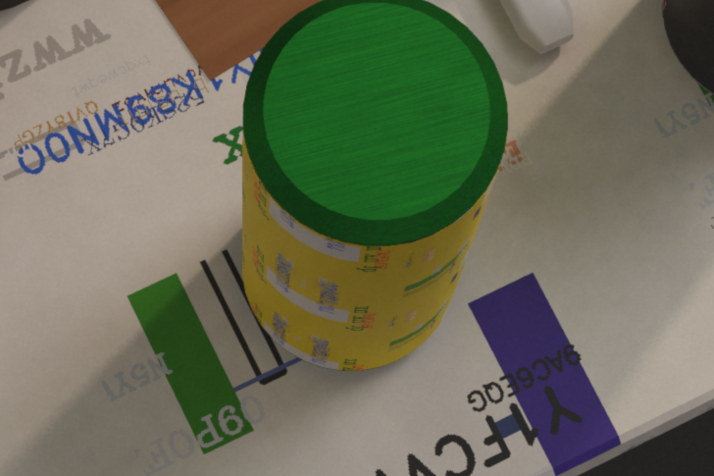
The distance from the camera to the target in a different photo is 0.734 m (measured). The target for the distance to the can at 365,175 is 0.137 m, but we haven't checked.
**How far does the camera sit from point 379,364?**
Approximately 0.622 m.

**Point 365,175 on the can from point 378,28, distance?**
Approximately 0.03 m.

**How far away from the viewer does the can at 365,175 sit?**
Approximately 0.503 m.

